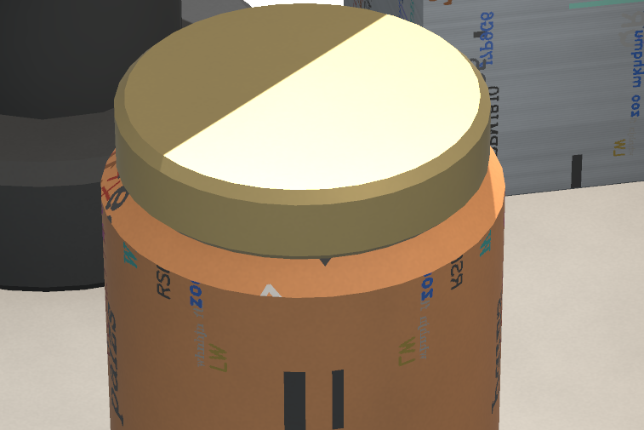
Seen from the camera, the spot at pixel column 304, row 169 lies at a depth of 735 mm.
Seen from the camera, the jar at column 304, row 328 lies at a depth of 740 mm.
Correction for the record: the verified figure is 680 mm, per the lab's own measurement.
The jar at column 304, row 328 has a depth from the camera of 680 mm.
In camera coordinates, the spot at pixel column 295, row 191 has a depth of 670 mm.
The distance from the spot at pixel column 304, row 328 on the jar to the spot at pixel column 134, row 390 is 41 mm.
